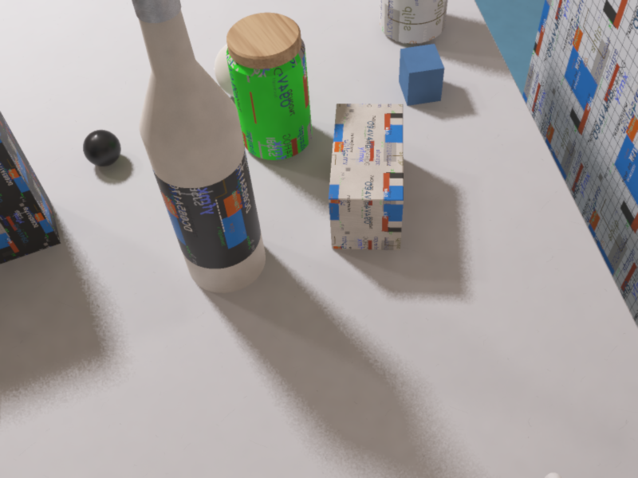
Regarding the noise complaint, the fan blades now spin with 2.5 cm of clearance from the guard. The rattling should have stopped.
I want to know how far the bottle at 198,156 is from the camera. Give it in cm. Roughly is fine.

51

